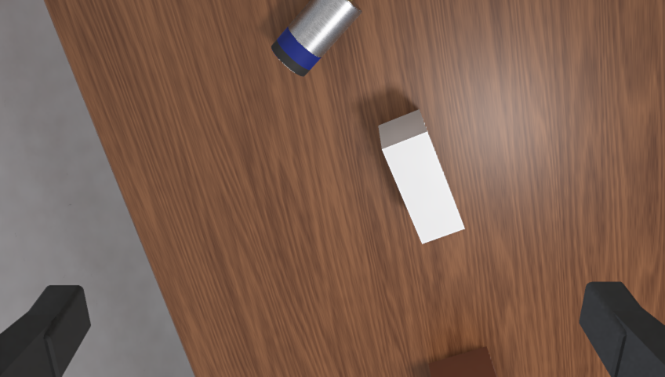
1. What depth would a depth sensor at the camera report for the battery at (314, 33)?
13.5in
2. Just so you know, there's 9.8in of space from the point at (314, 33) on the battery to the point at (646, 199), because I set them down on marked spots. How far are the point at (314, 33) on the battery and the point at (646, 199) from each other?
9.8in
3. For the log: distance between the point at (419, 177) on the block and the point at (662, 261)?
7.9in
